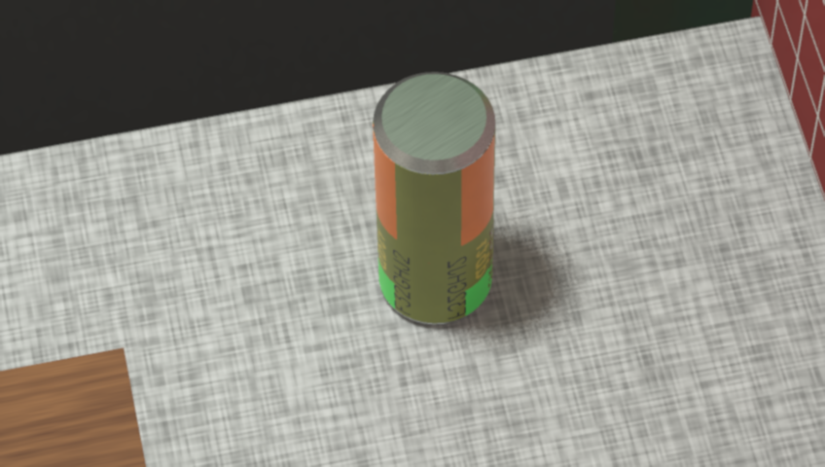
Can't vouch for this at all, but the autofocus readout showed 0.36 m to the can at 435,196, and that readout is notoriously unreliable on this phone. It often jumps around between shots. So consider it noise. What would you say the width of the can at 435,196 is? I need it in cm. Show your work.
Depth: about 130.8 cm
Edges: (376, 197), (493, 197)
Size in pixels = 493 - 376 = 117 px
Focal length: about 2970 px
Actual size = depth * size in pixels / focal length = 130.8 * 117 / 2970 = 5.2 cm
